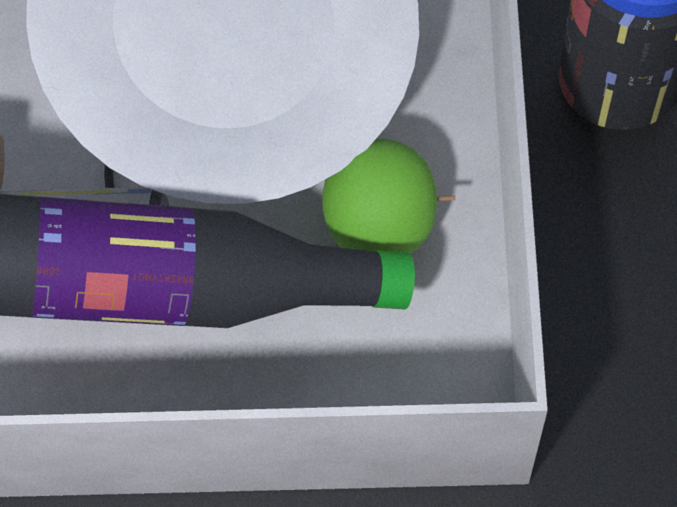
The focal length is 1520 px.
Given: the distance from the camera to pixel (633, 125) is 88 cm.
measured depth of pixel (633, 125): 88 cm.
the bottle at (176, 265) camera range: 73.9 cm.
